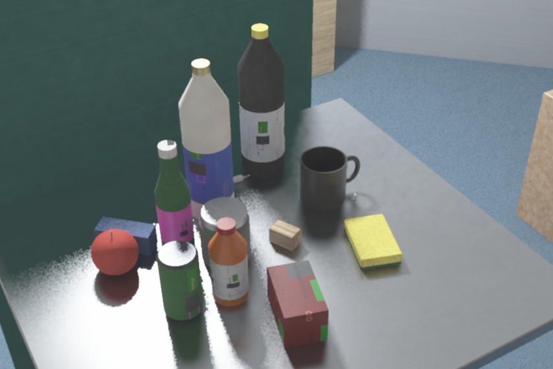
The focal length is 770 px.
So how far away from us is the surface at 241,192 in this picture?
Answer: around 152.3 centimeters
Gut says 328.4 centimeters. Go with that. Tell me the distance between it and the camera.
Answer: around 152.3 centimeters
